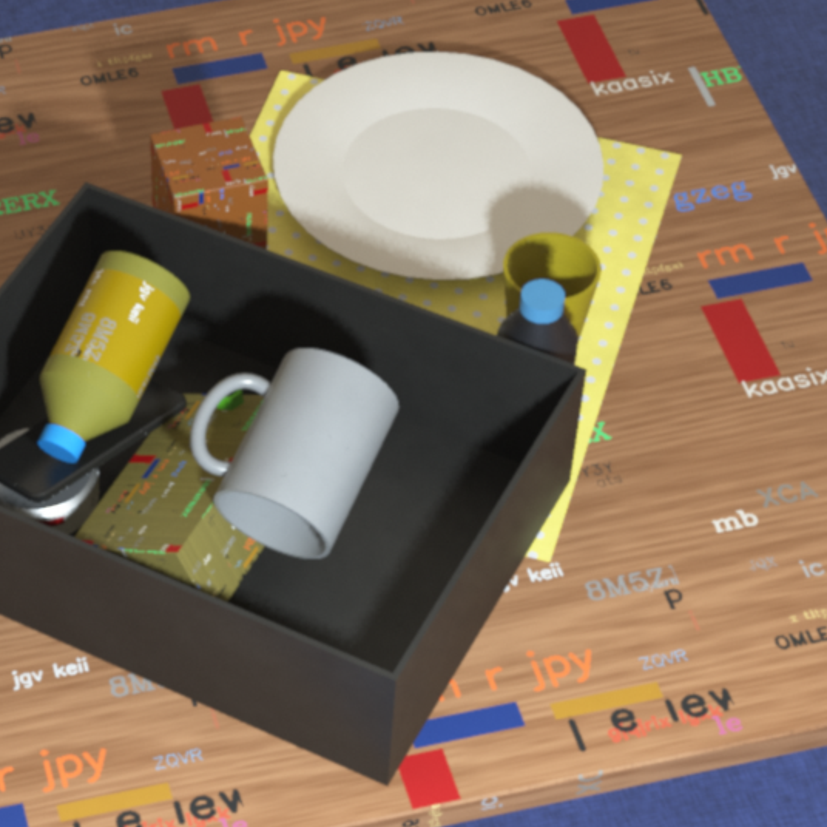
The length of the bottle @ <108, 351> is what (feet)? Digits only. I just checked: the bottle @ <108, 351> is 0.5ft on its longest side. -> 0.5
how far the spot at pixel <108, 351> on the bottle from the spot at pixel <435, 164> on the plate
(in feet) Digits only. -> 1.4
